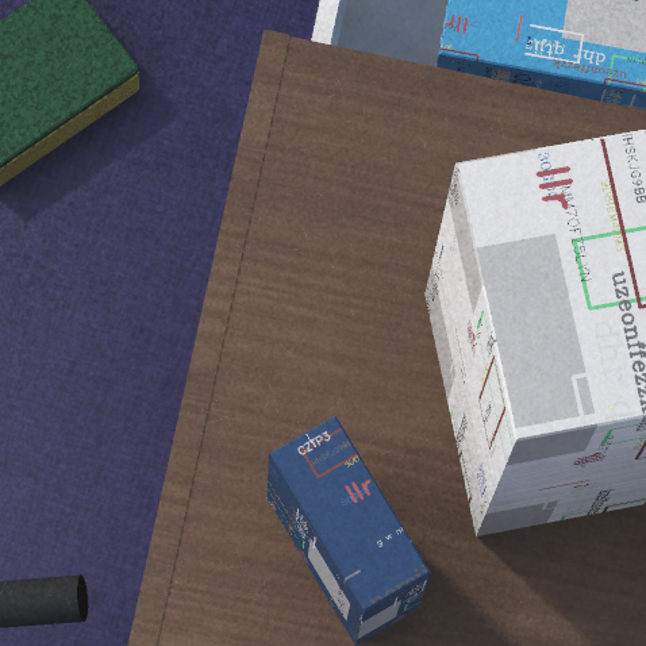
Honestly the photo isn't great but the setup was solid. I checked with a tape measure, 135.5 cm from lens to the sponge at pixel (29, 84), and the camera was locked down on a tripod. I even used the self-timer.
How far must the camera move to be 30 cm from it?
105.5 cm
